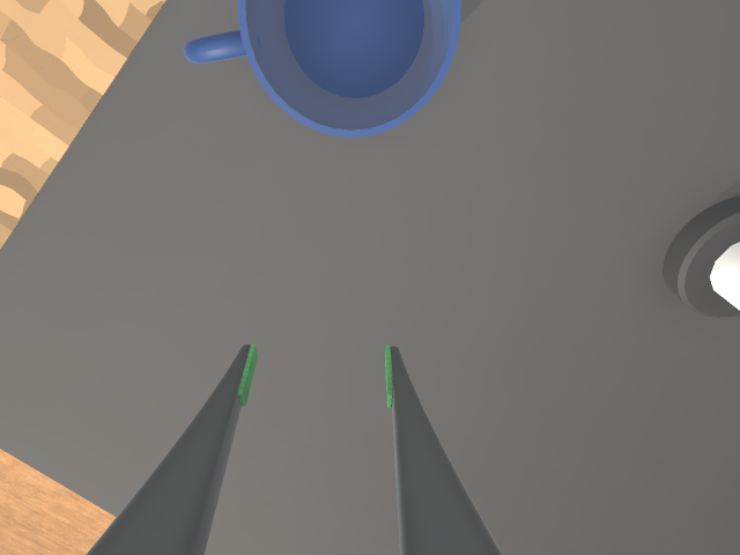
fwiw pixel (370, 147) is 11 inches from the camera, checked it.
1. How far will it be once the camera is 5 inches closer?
That would be 6 inches.
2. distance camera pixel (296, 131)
Depth: 10.8 inches.
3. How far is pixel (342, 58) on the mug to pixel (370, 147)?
2.1 inches
